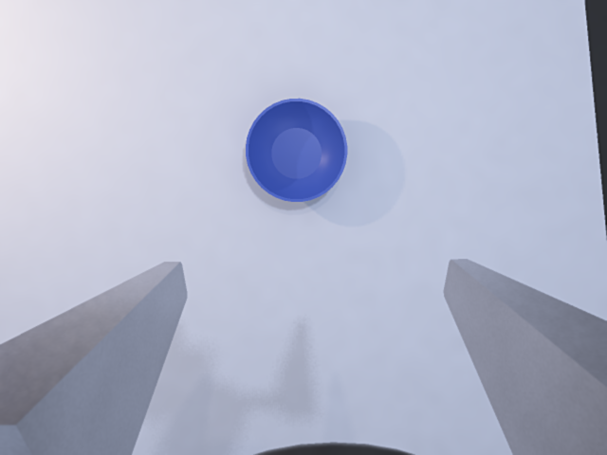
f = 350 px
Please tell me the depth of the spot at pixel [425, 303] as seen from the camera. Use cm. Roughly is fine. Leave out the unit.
43
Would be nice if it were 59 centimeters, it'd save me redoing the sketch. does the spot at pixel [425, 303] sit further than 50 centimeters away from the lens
no
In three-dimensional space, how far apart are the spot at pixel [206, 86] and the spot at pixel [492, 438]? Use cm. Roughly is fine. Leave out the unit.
56
